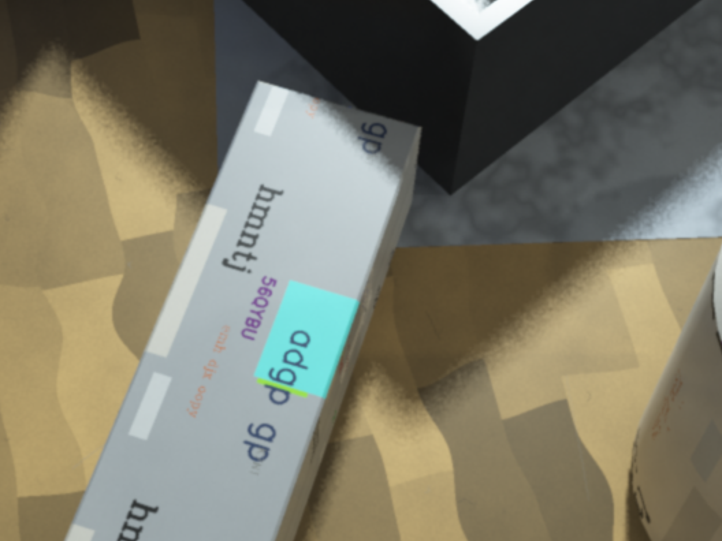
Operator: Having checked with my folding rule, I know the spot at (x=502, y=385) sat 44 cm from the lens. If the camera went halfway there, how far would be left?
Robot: 22 cm
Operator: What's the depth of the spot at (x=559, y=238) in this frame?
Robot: 46.1 cm
